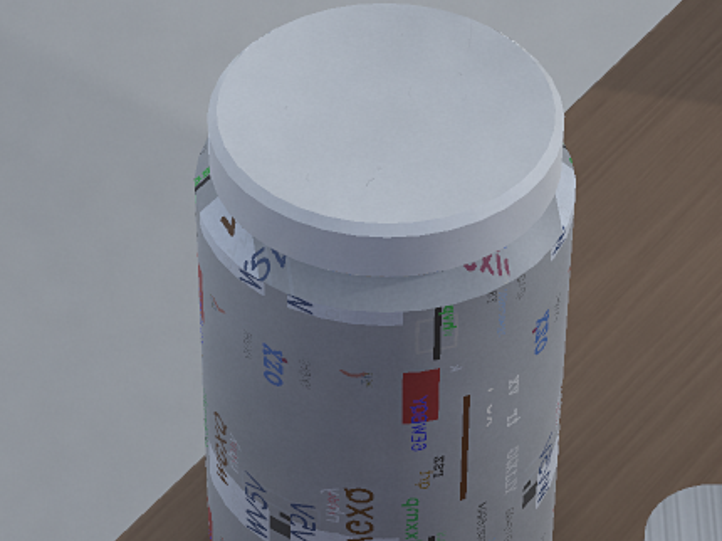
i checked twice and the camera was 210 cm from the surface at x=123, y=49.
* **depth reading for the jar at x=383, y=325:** 70.9 cm
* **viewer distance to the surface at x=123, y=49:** 210 cm
